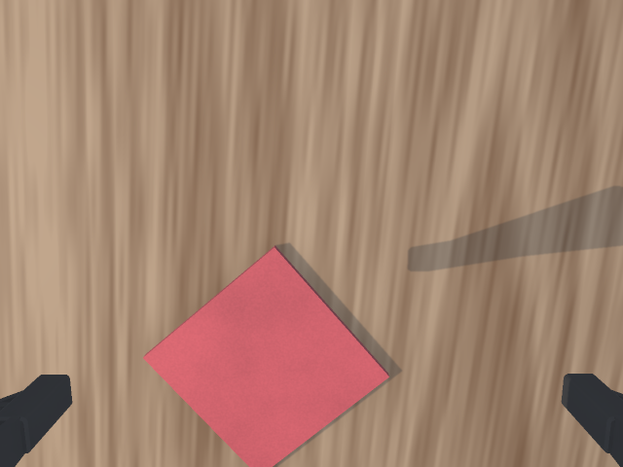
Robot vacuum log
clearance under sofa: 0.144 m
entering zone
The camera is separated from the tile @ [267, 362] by 0.169 m.
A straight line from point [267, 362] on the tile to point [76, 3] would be 0.121 m long.
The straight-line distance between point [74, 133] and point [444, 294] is 0.124 m.
